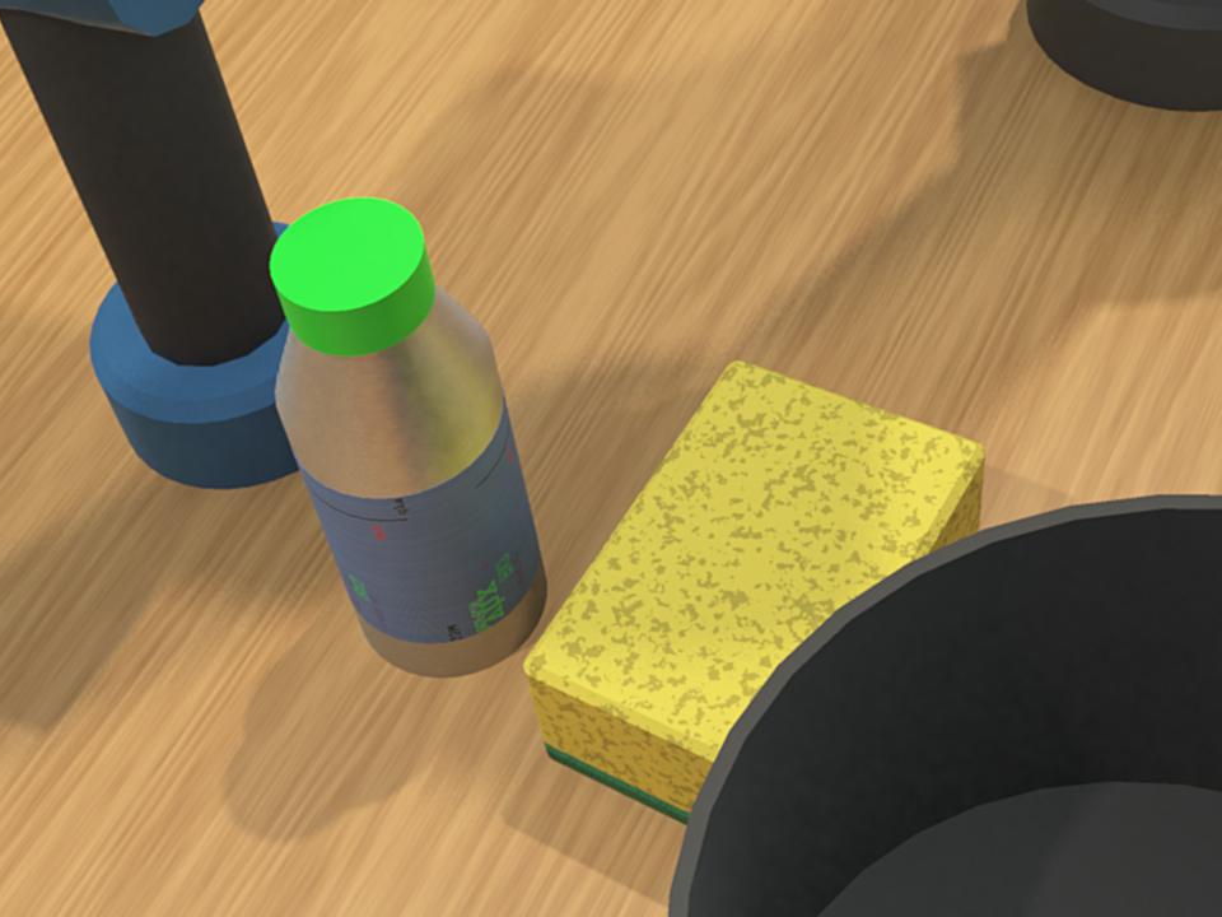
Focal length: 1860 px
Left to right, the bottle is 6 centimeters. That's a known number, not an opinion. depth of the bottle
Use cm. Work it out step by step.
Actual size ≈ 6.0 cm (given)
Opposite edges: (303, 474), (504, 399)
Size in pixels = √((504 - 303)² + (474 - 399)²) = 215 px
Depth = focal length · actual size / size in pixels = 1860 · 6.0 / 215 = 51.9 cm
